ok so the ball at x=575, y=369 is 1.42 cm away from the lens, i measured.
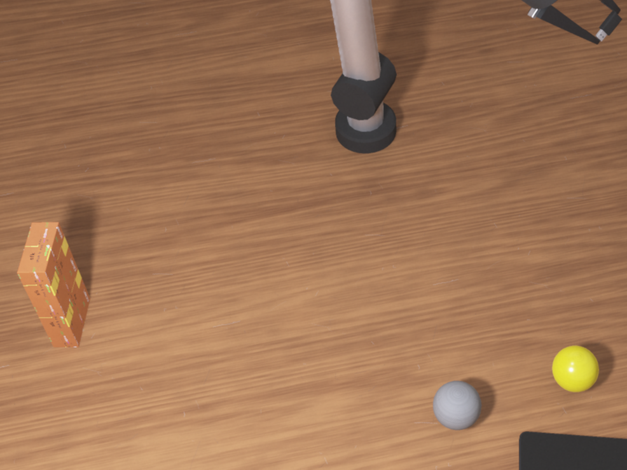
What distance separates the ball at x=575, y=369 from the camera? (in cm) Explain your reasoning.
1.42 cm can't be right, so I'll go by the picture.
Actual size ≈ 6.2 cm
Endpoints: (558, 352), (591, 385)
Apparent size = √((591 - 558)² + (385 - 352)²) = 47 px
Focal length ≈ 1020 px
Distance from the camera = focal length × actual size / apparent size = 1020 × 6.2 / 47 = 134.6 cm
